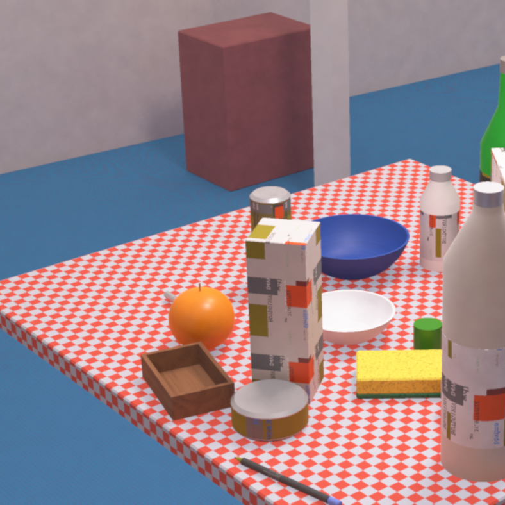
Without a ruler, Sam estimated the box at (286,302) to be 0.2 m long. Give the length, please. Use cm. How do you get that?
Depth ≈ 163.9 cm
Endpoints: (282, 219), (286, 381)
Size in pixels = √((286 - 282)² + (381 - 219)²) = 162 px
Focal length ≈ 1460 px
Actual size = depth · size in pixels / focal length = 163.9 · 162 / 1460 = 18.2 cm
